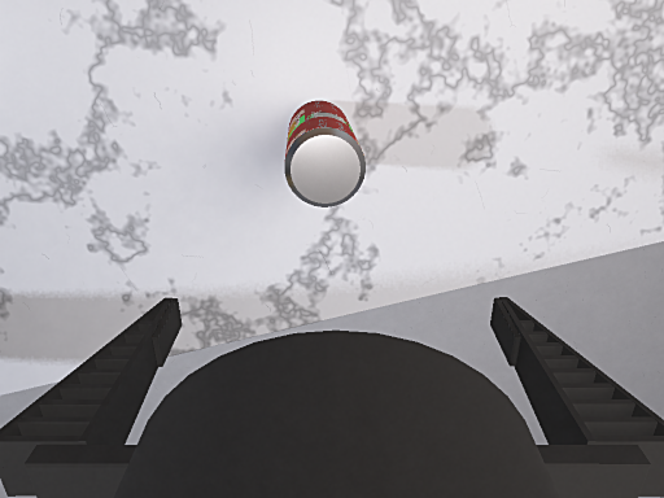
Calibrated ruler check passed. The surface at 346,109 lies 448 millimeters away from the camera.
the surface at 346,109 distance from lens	448 millimeters
